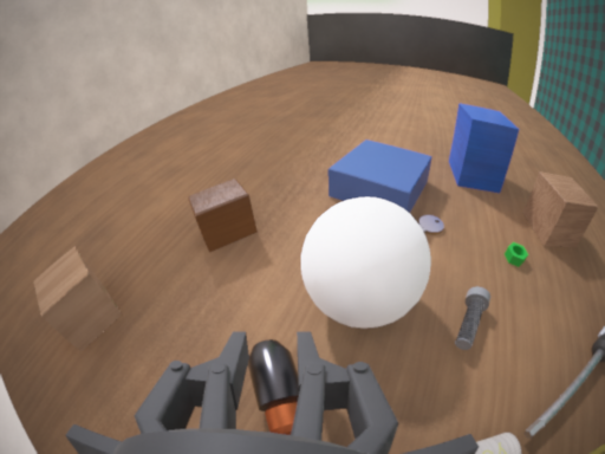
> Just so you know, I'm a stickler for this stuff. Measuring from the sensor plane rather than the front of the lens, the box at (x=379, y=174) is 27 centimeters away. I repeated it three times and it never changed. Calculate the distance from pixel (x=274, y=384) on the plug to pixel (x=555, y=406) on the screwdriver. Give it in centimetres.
approx. 18.3 cm
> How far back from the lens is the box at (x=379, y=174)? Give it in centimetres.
27 cm
